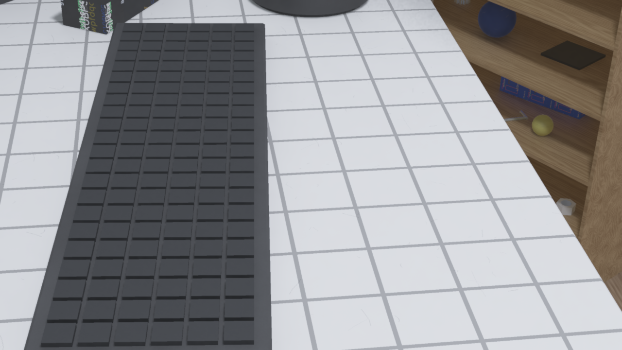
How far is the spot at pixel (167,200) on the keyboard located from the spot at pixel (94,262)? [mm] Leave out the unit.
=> 76
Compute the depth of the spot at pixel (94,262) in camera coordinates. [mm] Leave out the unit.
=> 614
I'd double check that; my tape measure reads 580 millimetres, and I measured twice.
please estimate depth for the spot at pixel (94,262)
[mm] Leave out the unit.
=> 580
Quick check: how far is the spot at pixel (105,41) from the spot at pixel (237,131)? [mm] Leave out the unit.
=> 213
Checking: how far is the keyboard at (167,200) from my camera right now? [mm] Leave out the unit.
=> 635
